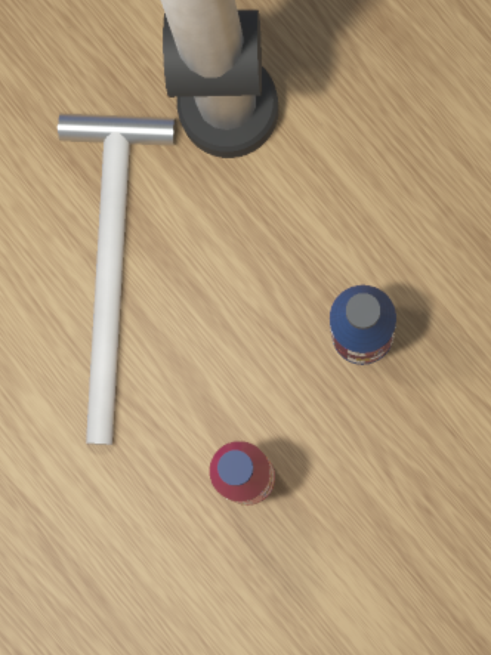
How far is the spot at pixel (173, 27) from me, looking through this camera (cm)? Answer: 139 centimeters.
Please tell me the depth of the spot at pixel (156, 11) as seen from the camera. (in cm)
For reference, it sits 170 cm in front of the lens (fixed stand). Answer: 170 centimeters.
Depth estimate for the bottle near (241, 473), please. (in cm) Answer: 147 centimeters.
